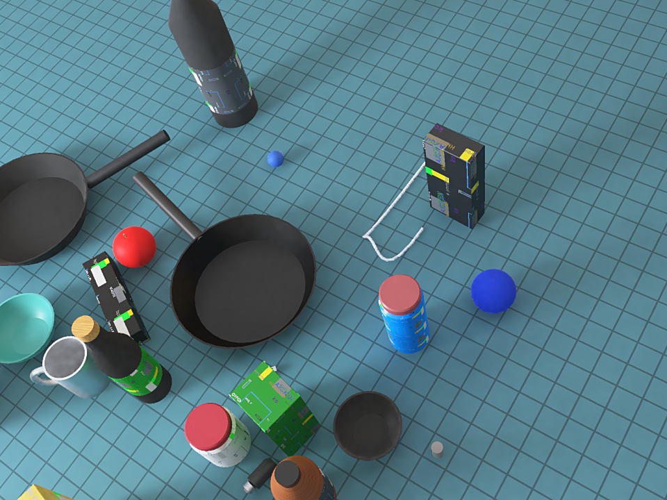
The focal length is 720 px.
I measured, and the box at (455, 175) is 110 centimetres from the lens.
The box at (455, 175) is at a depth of 110 centimetres.
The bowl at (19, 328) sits 126.8 centimetres from the camera.
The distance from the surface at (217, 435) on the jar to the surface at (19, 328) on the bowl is 48.7 centimetres.
